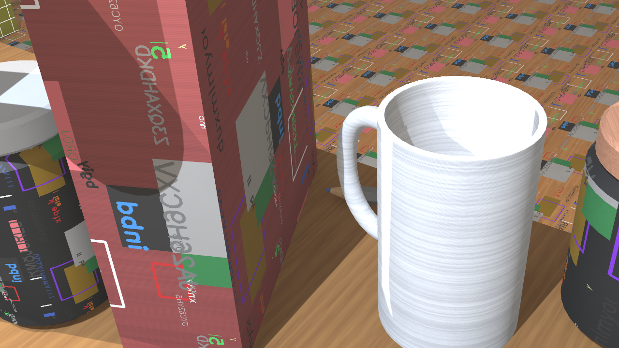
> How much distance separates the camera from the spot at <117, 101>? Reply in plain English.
It's roughly 259mm from the lens.
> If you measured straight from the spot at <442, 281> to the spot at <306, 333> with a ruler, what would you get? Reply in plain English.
79mm
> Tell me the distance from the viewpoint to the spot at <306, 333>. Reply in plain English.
Depth: 345mm.
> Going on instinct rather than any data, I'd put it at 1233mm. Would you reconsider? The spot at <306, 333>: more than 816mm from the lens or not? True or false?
false
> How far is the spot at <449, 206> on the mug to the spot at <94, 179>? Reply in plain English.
138mm
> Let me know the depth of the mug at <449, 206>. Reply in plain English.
About 276mm.
